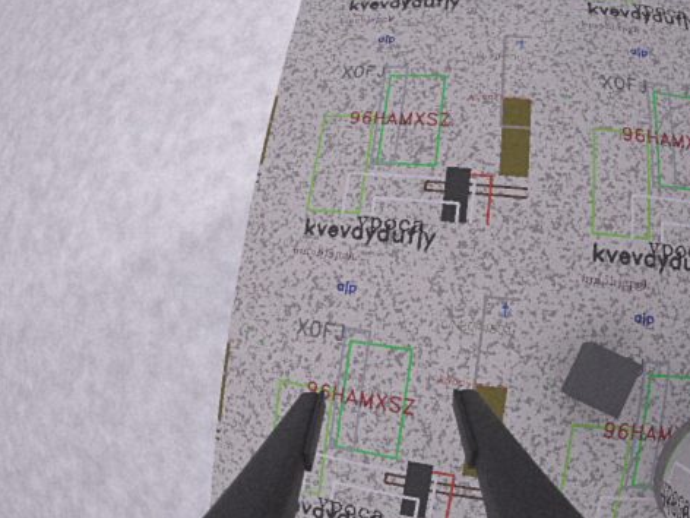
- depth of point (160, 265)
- 120.3 cm
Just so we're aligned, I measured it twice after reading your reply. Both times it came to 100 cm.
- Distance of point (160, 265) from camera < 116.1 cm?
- yes
